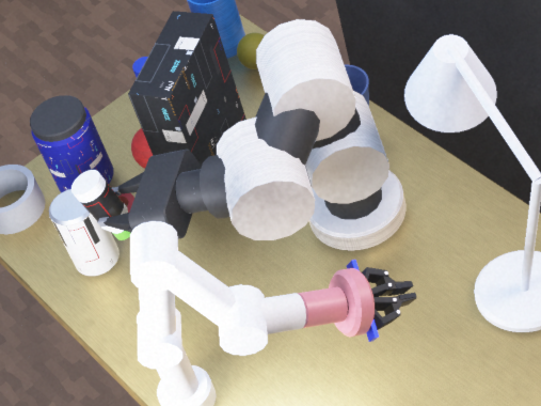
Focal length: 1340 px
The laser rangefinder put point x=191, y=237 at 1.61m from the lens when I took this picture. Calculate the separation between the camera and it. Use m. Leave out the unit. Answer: 1.61
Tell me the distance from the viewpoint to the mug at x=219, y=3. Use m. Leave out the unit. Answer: 1.74
